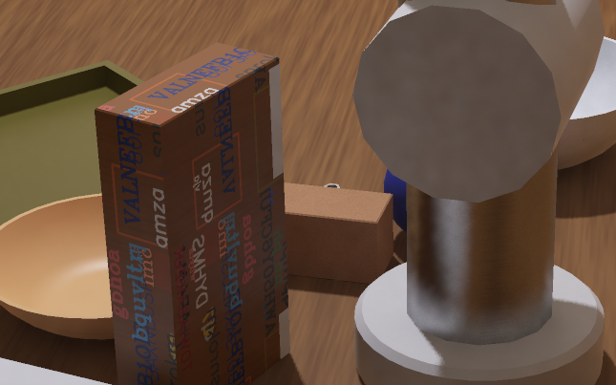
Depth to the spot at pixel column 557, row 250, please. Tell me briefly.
Roughly 43.7 inches from the viewpoint.
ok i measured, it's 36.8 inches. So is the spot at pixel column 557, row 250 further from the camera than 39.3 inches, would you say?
nope
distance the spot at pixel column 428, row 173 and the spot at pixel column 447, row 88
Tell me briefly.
I get 1.6 inches.
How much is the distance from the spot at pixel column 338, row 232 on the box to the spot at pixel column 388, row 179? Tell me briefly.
1.8 inches
